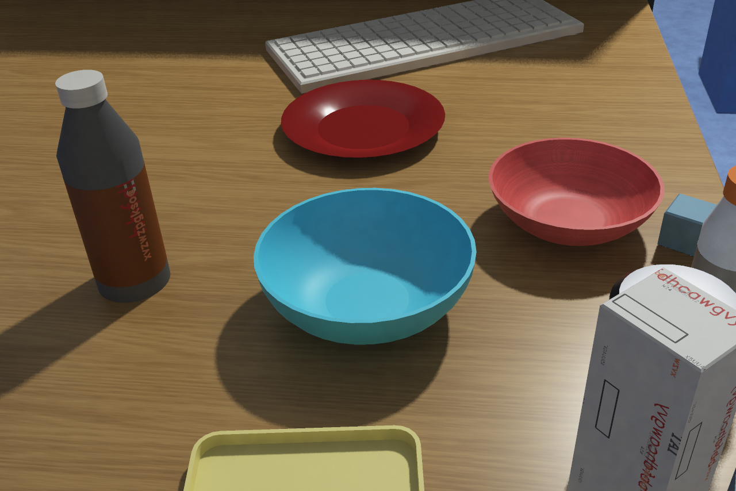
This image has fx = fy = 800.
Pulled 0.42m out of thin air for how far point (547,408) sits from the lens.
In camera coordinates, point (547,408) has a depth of 0.501m.
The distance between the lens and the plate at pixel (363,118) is 0.808m.
